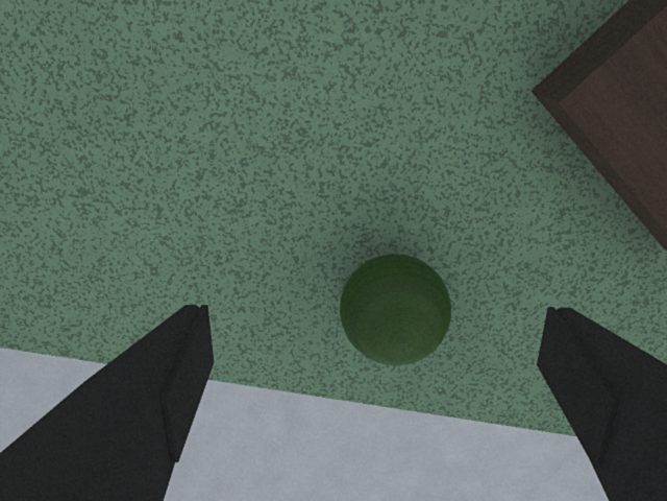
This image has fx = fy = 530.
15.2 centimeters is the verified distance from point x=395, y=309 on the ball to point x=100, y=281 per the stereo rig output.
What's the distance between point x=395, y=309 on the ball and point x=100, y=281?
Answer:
15.2 centimeters
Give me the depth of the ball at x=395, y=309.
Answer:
22.4 centimeters
